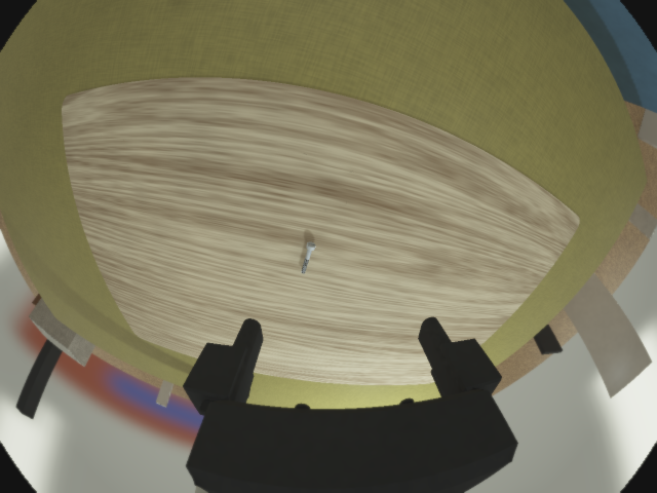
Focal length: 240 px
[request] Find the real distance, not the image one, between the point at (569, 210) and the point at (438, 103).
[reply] 8.5 inches
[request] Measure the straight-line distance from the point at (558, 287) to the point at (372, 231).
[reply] 13.9 inches
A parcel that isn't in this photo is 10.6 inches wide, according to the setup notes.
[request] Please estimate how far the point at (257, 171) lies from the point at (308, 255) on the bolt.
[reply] 3.2 inches
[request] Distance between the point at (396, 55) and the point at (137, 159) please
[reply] 8.6 inches
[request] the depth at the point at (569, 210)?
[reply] 6.8 inches
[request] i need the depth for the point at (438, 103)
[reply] 5.2 inches
